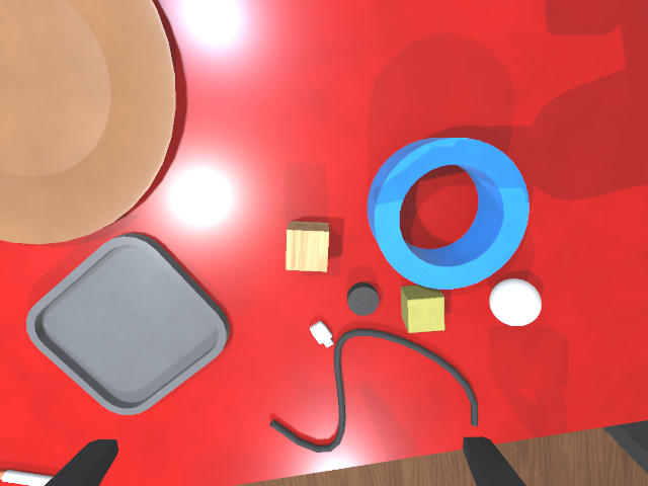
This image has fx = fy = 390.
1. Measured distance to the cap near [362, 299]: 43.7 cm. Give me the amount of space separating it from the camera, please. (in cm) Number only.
43.7
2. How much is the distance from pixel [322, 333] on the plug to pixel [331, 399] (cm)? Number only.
9.6
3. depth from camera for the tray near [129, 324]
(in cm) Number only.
45.6
